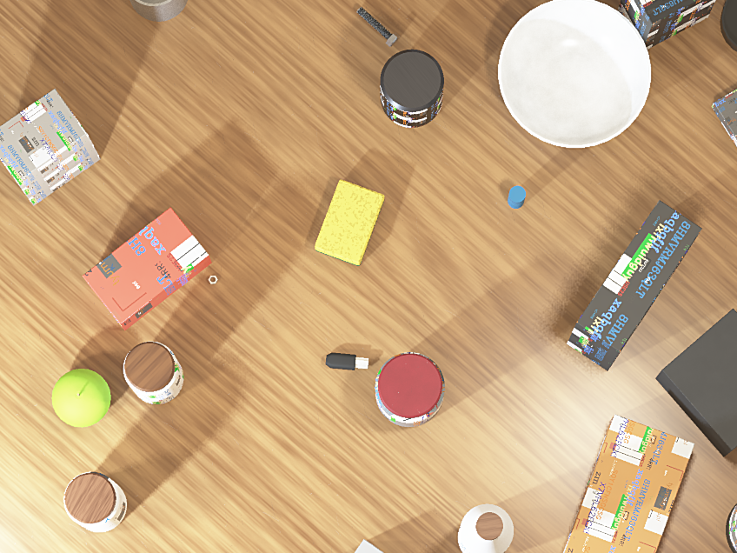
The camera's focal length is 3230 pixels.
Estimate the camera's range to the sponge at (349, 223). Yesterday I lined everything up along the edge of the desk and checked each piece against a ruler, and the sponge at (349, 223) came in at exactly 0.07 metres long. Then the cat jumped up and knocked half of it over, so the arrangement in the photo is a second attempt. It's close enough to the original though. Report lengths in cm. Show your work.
Real size ~ 7.0 cm (your figure)
Edges: (336, 257), (362, 187)
Apparent size = sqrt((362 - 336)**2 + (257 - 187)**2) = 75 px
Depth = focal length * real size / apparent size = 3230 * 7.0 / 75 = 301.5 cm
